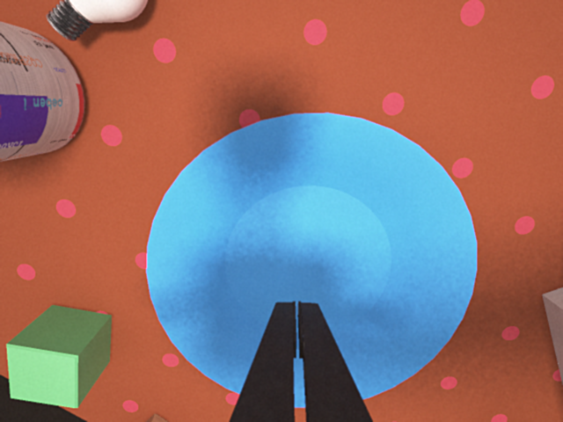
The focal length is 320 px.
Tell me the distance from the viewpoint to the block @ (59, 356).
Approx. 154 mm.

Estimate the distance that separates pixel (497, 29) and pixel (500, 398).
Approx. 209 mm.

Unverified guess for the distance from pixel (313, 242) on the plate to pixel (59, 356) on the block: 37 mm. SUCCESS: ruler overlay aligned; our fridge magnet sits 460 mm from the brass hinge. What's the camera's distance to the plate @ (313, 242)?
Approx. 166 mm.

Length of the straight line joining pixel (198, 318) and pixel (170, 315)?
Approx. 15 mm.

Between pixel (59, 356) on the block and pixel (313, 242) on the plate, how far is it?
Approx. 134 mm.

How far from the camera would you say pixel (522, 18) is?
Approx. 138 mm.

